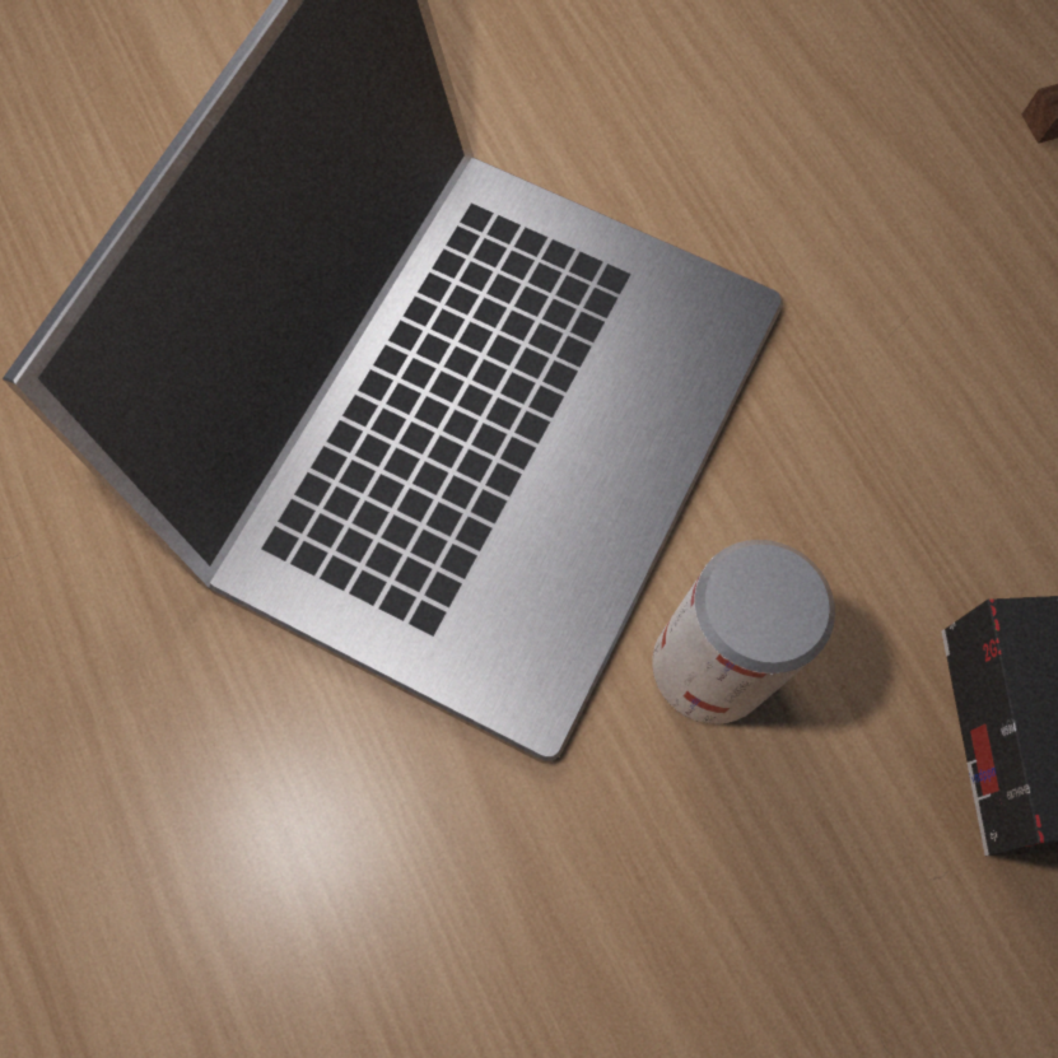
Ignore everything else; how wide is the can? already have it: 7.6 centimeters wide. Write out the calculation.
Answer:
Physical size ≈ 7.6 cm, as given
So the width is 7.6 cm.
